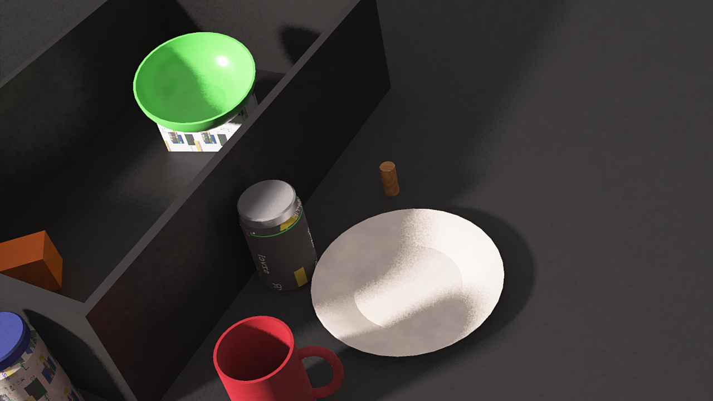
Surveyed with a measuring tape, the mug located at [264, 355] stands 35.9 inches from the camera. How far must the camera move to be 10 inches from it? 25.9 inches
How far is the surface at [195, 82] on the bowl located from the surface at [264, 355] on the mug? ~20.1 inches
